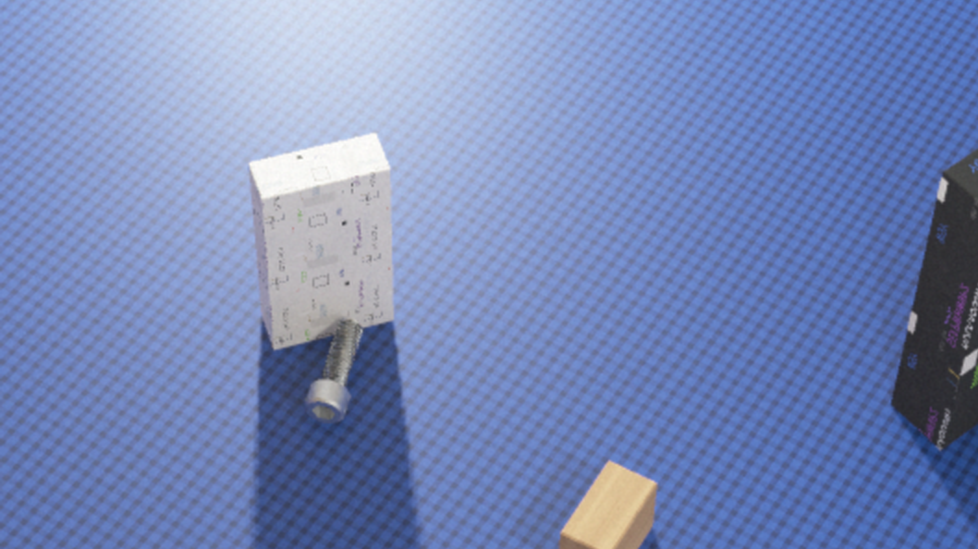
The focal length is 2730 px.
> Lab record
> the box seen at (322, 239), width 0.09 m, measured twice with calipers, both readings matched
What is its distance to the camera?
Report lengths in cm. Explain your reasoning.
Physical span: about 9.0 cm (as stated)
Edges: (255, 247), (391, 235)
Span in the image = sqrt((391 - 255)^2 + (247 - 235)^2) = 137 px
Distance from the camera = focal length * physical span / span in the image = 2730 * 9.0 / 137 = 179.3 cm
